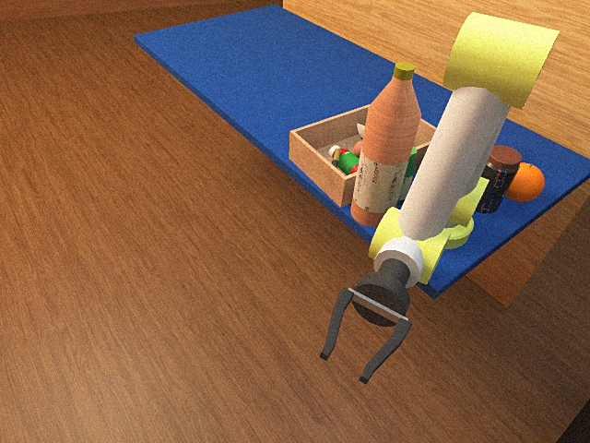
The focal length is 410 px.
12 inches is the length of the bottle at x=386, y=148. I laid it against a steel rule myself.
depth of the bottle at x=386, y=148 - 26 inches
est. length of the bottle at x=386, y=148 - 12 inches
